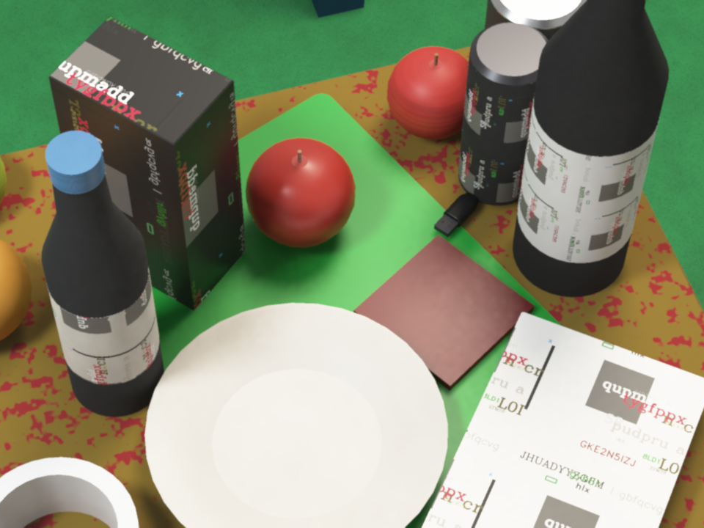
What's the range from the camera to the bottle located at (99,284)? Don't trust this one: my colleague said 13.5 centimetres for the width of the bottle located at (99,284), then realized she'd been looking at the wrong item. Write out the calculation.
Real span: about 5.8 cm
Edges: (47, 285), (147, 261)
Apparent span = sqrt((147 - 47)^2 + (285 - 261)^2) = 103 px
Focal length: about 1740 px
Distance from the camera = focal length * real span / apparent span = 1740 * 5.8 / 103 = 98.0 cm
